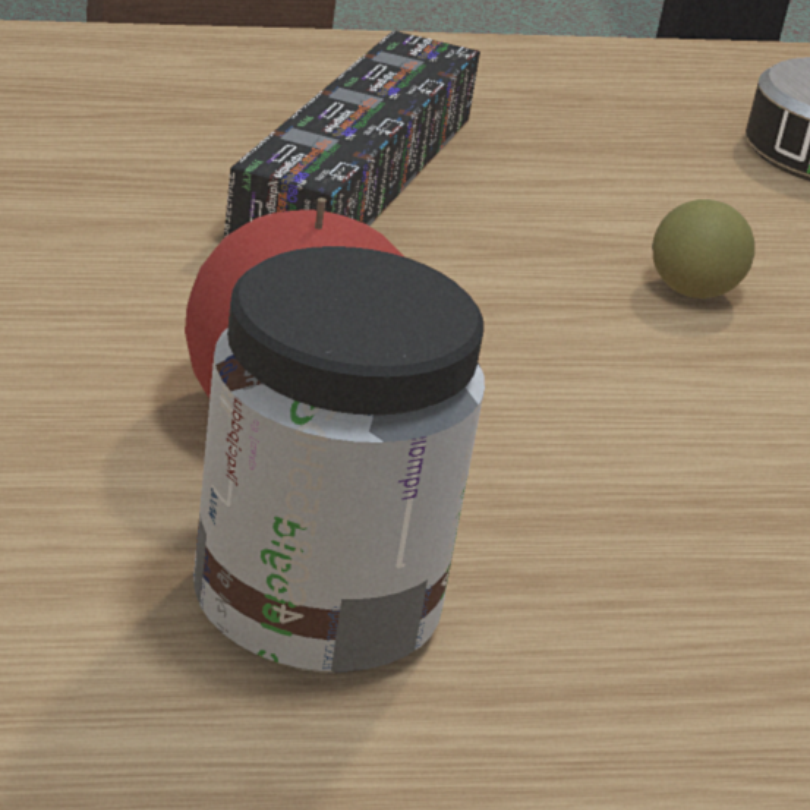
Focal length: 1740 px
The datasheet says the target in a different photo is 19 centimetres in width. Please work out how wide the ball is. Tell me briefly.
In reality, the ball is 3.9 centimetres wide.

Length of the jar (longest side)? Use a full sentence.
The span of the jar along its longest direction is 11.9 centimetres.

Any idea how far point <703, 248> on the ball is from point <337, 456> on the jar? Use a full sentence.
A straight line from point <703, 248> on the ball to point <337, 456> on the jar would be 29 centimetres long.

